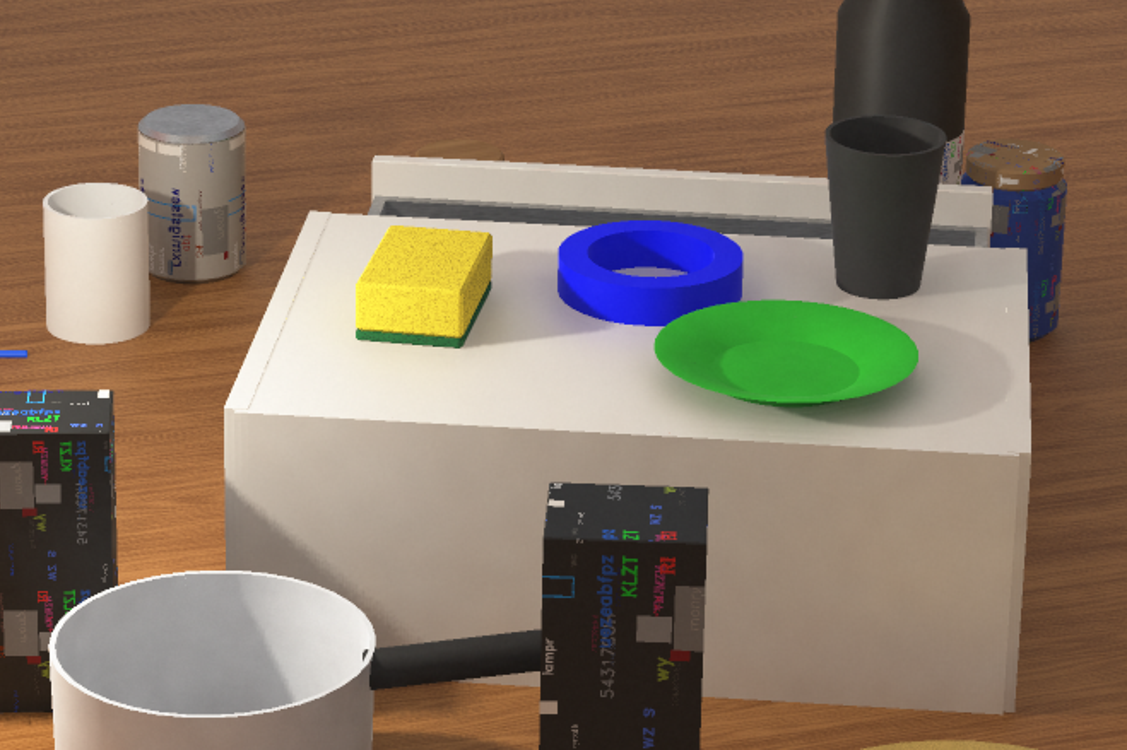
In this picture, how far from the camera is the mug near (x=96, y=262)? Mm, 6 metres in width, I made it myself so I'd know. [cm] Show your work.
6 metres can't be right, so I'll go by the picture.
Real size ≈ 6.8 cm
Edges: (46, 264), (148, 262)
Size in the image = √((148 - 46)² + (264 - 262)²) = 102 px
Focal length ≈ 4110 px
Depth = focal length × real size / size in the image = 4110 × 6.8 / 102 = 274.0 cm
